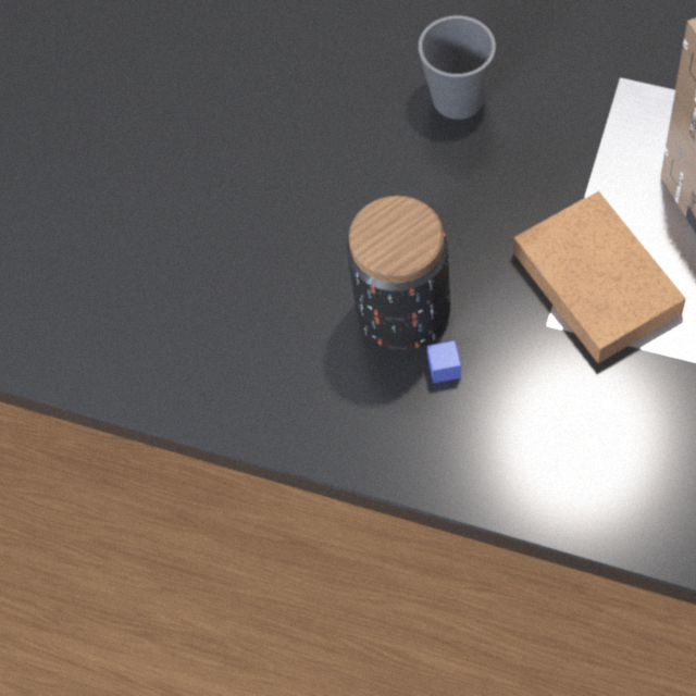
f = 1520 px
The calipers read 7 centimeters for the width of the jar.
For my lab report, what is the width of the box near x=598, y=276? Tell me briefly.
8.6 centimeters

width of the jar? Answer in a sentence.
The stated value is 7 centimeters.

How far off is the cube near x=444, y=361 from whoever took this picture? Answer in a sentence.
The camera is 113.6 centimeters from the cube near x=444, y=361.

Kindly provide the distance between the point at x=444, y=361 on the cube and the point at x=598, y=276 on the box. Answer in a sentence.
I get 13.8 centimeters.

